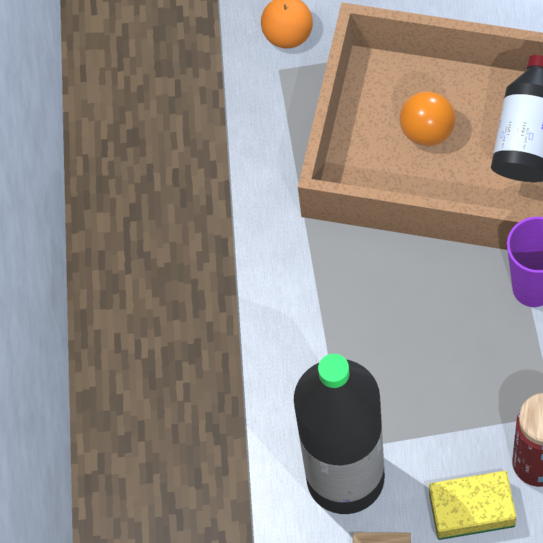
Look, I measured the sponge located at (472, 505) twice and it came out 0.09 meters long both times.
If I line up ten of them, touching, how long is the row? 0.9 meters
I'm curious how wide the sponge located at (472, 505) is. roughly 0.06 meters
